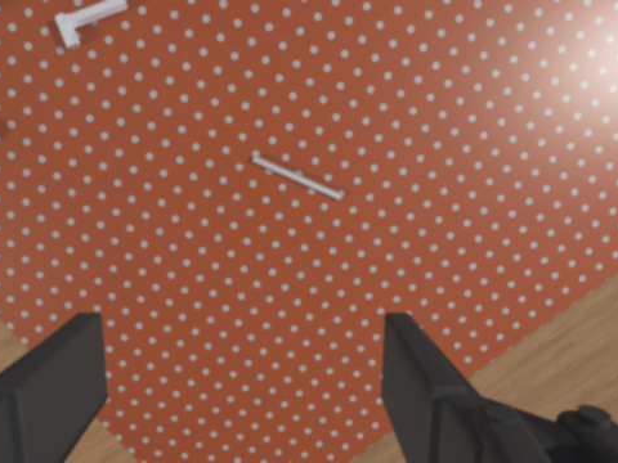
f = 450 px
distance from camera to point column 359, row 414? 31.8 centimeters
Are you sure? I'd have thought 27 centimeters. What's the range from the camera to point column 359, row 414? 31.8 centimeters
